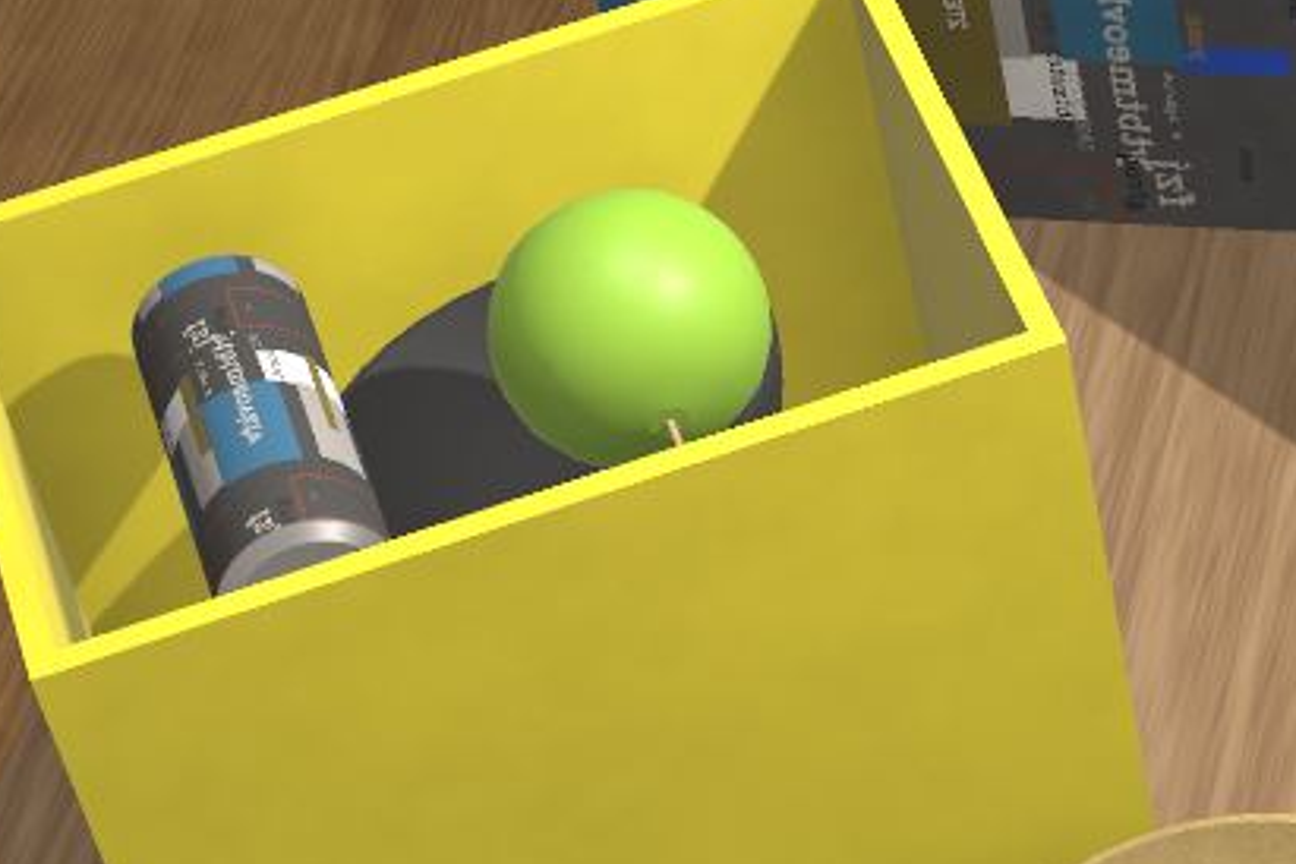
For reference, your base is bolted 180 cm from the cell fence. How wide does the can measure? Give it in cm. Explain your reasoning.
Distance ≈ 153.3 cm
Opposite edges: (164, 443), (335, 386)
Apparent size = sqrt((335 - 164)^2 + (443 - 386)^2) = 180 px
Focal length ≈ 5290 px
Real size = distance * apparent size / focal length = 153.3 * 180 / 5290 = 5.2 cm
